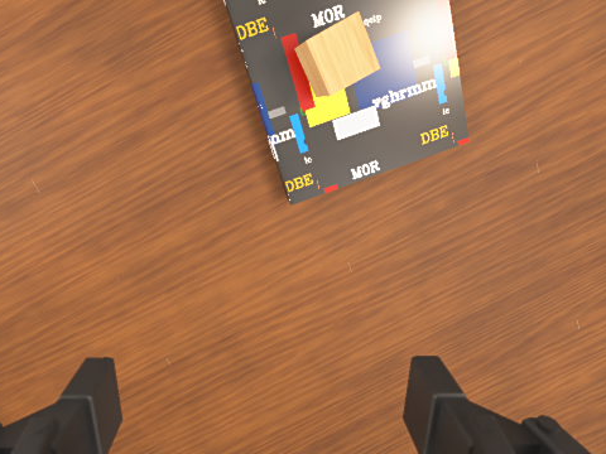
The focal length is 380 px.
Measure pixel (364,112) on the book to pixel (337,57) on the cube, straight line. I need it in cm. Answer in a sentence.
I'd say 5.5 centimeters.
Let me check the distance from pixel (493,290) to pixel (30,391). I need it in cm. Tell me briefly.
approx 40.2 centimeters
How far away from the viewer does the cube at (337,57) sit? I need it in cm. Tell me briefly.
22.2 centimeters from the camera.
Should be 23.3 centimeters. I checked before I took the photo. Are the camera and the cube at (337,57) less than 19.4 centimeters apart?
No
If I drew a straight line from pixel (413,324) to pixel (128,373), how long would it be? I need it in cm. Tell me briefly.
26.2 centimeters
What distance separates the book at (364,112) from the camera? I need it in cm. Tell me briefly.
28.2 centimeters.
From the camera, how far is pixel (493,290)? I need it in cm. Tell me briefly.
37.8 centimeters from the camera.
